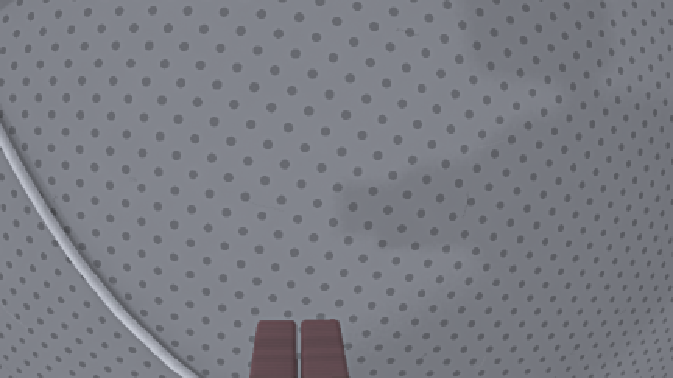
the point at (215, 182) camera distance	16 cm
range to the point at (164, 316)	16.9 cm
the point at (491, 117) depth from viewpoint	16.5 cm
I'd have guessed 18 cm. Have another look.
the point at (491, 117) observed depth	16.5 cm
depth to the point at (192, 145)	15.6 cm
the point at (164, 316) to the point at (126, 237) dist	3.8 cm
